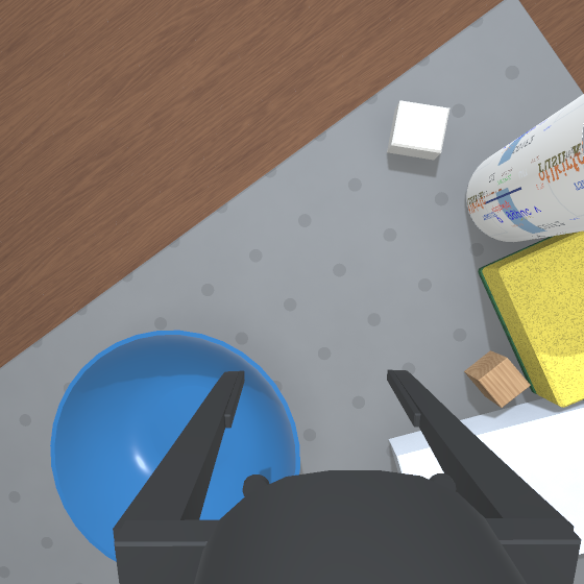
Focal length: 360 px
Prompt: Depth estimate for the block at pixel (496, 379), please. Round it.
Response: Approx. 10 in

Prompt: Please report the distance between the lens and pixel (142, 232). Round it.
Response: Approx. 39 in

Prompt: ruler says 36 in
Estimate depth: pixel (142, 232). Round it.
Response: 36 in

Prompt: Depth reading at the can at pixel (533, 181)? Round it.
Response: Approx. 7 in

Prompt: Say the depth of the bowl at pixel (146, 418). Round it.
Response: Approx. 10 in

